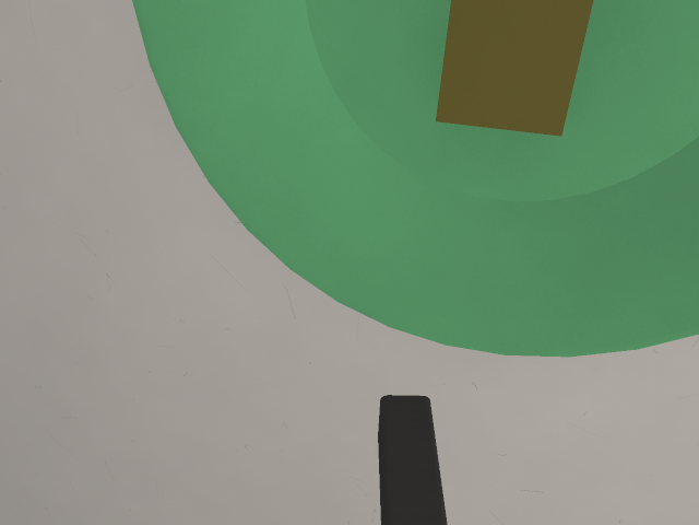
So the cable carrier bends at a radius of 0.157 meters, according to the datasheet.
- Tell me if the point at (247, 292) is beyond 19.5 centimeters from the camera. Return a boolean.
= true
